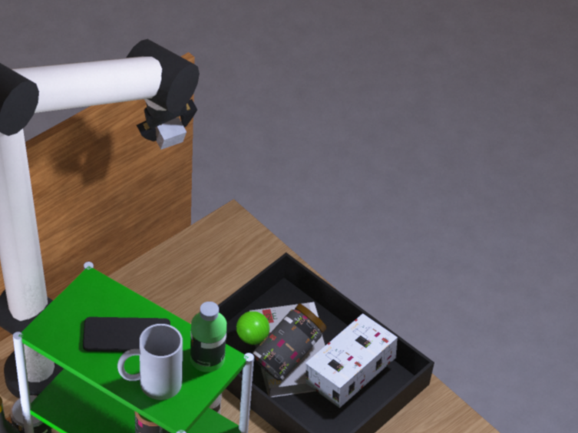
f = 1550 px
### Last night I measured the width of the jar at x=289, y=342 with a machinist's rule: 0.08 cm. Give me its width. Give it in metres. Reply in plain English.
0.08 cm can't be right. It looks like about 0.08 m.

